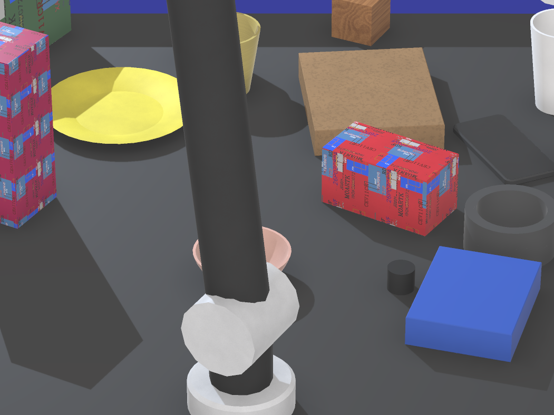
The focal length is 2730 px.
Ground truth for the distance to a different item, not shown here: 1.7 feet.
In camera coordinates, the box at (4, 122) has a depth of 10 feet.
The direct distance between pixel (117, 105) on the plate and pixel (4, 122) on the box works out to 1 foot.
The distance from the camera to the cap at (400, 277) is 9 feet.
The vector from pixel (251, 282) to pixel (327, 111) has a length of 2 feet.
